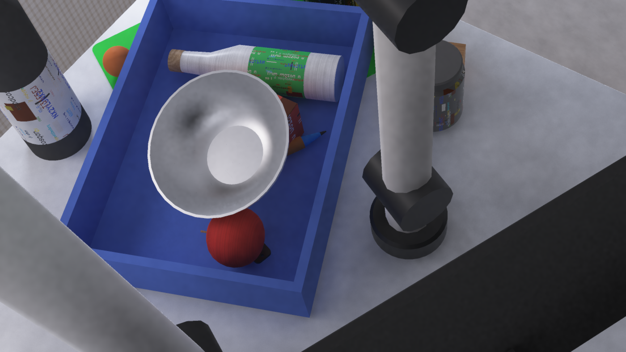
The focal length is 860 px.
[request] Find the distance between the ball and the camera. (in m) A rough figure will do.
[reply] 1.16 metres
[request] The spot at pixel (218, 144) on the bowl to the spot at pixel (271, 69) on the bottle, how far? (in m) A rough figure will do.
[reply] 0.13 metres
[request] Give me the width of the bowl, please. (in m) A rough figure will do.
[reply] 0.17 metres
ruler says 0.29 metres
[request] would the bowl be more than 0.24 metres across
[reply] yep
